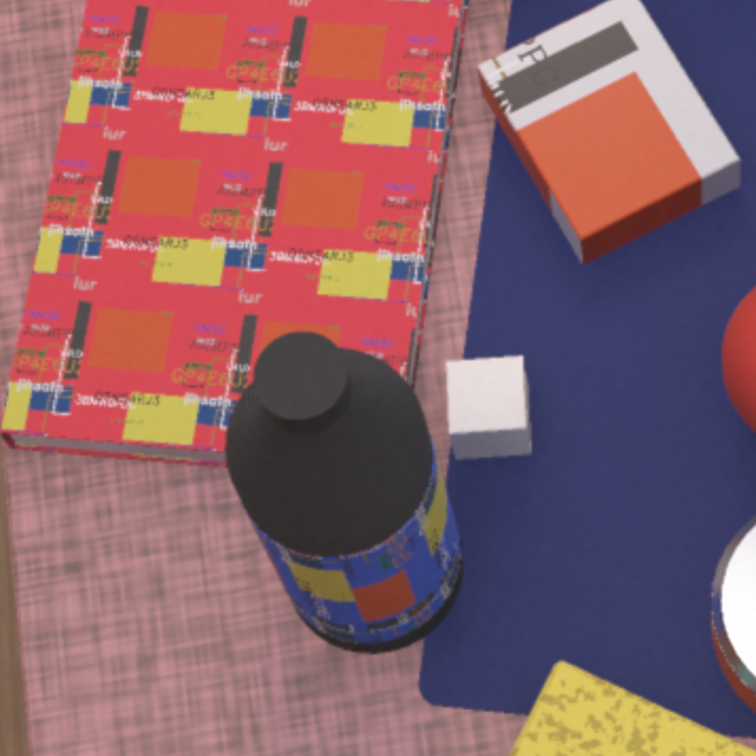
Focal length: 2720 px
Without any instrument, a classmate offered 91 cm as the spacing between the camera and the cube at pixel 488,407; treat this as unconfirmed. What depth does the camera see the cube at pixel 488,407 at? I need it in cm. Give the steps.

Physical size ≈ 3.0 cm
Edge pixels: (450, 410), (528, 404)
Size in the image = √((528 − 450)² + (410 − 404)²) = 78 px
Distance = focal length × physical size ÷ size in the image = 2720 × 3.0 ÷ 78 = 104.6 cm
